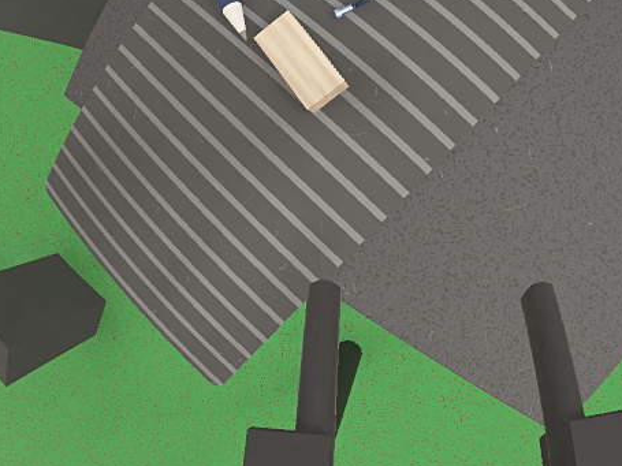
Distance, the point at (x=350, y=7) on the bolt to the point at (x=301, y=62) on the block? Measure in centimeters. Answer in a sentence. It's about 5.6cm.
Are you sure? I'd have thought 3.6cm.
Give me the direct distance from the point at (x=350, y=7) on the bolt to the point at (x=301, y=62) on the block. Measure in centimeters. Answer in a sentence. It's about 5.6cm.
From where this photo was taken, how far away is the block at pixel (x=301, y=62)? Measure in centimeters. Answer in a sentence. The block at pixel (x=301, y=62) sits about 25.9cm away.
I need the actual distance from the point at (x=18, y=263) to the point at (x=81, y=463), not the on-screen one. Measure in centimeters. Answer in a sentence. It comes to 121.8cm.
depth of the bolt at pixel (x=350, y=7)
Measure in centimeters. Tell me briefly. Somewhere near 25.6cm.
